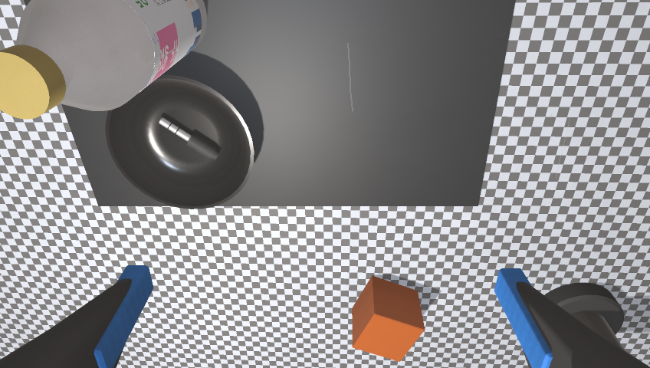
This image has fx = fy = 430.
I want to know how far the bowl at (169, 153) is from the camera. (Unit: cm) 40.4 centimeters
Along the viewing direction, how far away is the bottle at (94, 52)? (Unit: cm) 21.3 centimeters
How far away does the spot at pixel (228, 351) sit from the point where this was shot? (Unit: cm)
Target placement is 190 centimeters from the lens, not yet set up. 55.7 centimeters
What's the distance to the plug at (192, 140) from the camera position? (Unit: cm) 38.4 centimeters
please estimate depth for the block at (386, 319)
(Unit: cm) 43.2 centimeters
